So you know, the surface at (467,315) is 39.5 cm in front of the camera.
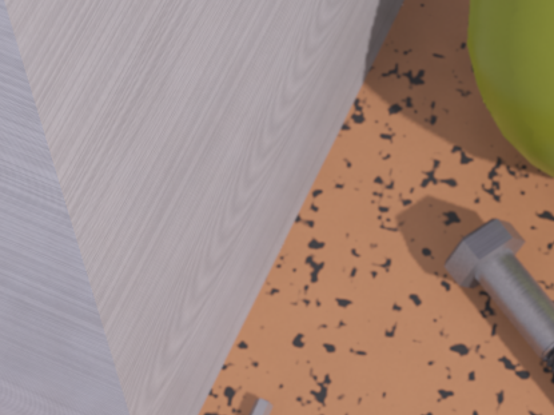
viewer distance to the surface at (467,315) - 39.5 cm.
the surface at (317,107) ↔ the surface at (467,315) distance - 5.7 cm.
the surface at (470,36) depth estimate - 38.4 cm.
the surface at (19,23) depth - 20.9 cm.
